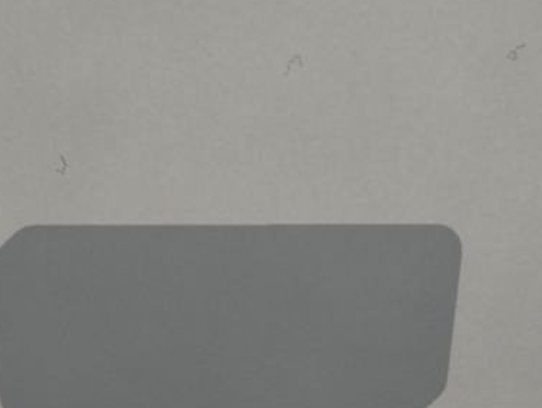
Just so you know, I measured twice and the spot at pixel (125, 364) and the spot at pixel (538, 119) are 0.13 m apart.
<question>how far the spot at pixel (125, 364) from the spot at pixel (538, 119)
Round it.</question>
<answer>0.13 m</answer>
